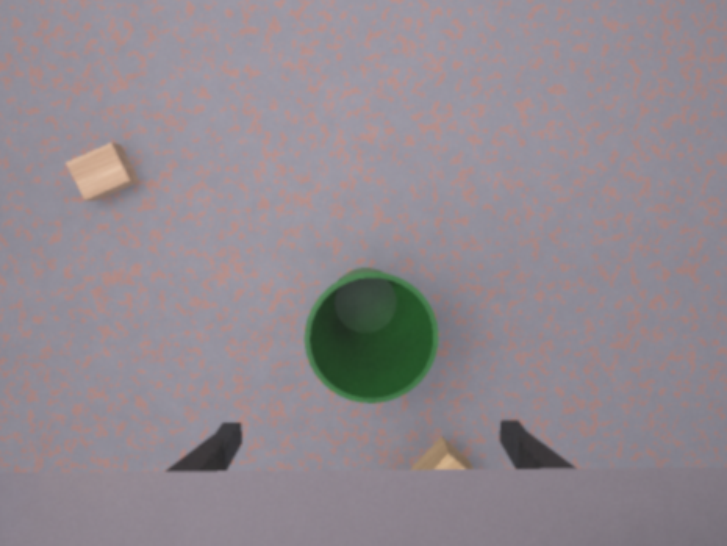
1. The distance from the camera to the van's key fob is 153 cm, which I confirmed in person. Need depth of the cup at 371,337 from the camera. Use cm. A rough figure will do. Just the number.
39
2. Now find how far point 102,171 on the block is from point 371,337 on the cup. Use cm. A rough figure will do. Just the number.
22
